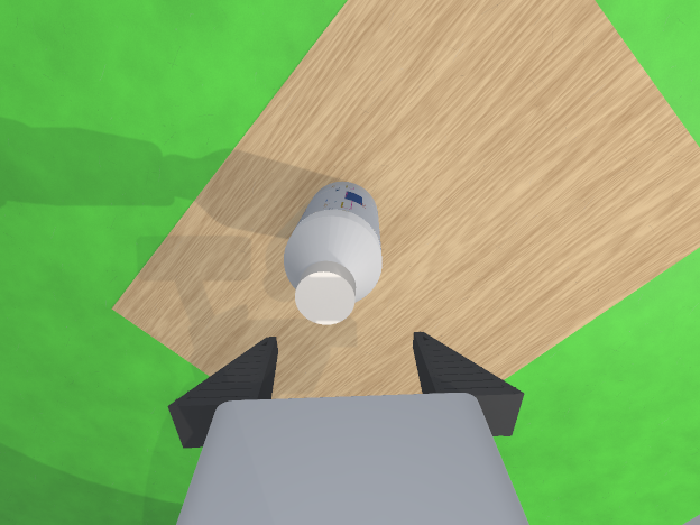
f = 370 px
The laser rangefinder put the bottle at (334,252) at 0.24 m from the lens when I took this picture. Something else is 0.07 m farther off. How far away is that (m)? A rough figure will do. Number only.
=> 0.31
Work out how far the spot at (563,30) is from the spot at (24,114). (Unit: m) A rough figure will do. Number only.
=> 0.5
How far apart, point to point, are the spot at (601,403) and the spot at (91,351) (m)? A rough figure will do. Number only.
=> 0.66
